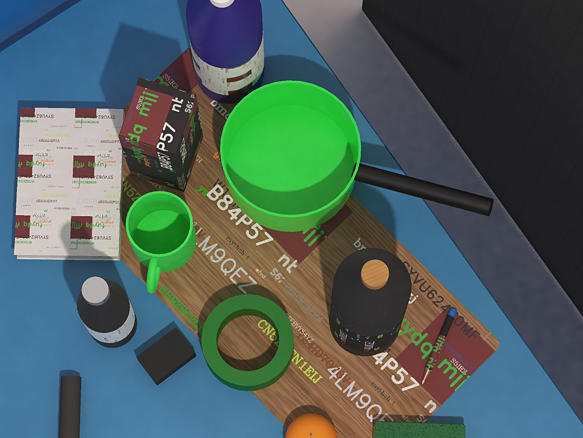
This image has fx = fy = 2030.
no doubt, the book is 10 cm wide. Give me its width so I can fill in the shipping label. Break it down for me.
Actual size ≈ 10.0 cm (as stated)
So the width is 10.0 cm.
